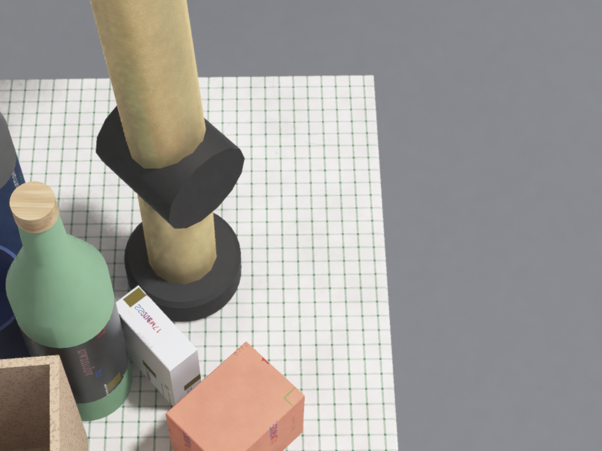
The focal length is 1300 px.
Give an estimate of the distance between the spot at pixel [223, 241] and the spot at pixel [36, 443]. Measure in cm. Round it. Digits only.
24
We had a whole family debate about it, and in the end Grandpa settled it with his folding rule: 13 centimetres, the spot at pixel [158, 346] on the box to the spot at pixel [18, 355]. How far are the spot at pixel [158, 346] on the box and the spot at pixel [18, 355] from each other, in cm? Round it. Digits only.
13
